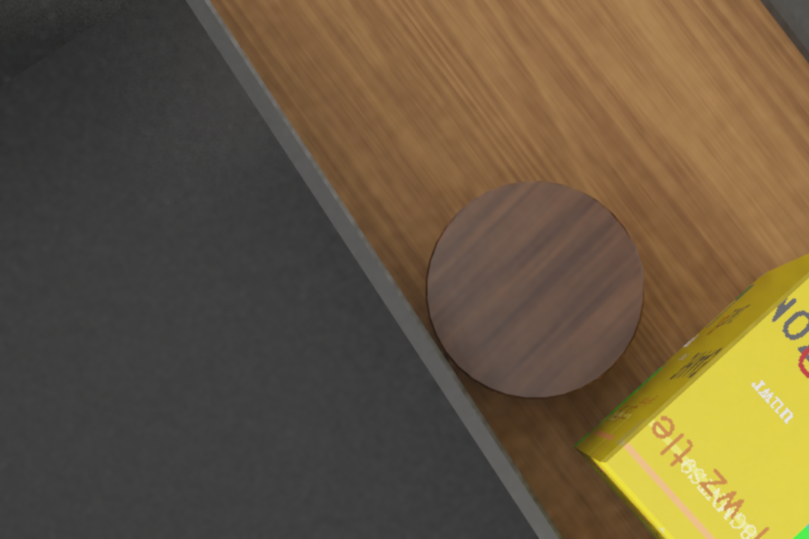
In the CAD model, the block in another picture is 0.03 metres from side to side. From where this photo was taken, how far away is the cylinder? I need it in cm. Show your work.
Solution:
Physical size: about 5.0 cm
Endpoints: (425, 290), (644, 290)
Apparent size = 644 - 425 = 219 px
Focal length: about 1540 px
Depth = focal length * physical size / apparent size = 1540 * 5.0 / 219 = 35.2 cm
